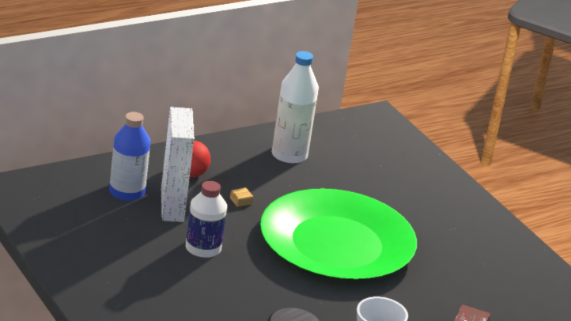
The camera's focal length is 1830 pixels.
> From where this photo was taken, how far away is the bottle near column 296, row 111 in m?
3.22m.
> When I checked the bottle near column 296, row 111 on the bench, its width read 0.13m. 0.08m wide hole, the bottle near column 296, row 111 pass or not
No.
